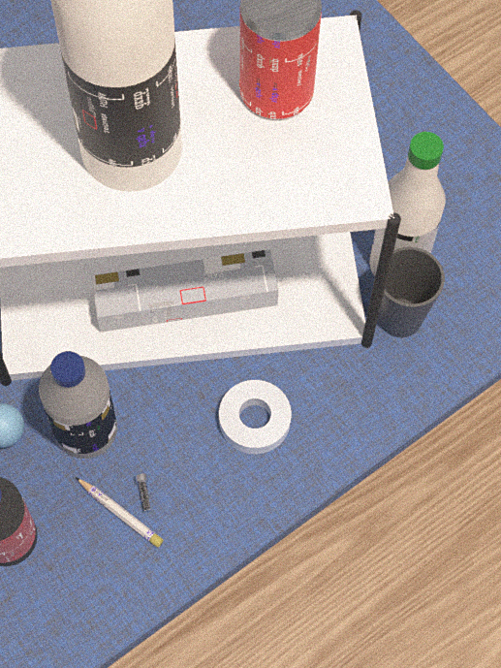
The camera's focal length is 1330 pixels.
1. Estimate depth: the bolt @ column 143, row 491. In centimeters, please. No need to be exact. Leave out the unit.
129
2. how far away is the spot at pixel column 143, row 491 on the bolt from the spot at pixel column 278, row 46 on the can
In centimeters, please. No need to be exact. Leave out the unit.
46
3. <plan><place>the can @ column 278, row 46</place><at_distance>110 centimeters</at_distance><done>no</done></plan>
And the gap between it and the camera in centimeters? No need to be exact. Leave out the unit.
106
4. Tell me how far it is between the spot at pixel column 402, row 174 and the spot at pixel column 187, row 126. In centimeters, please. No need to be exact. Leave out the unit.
21
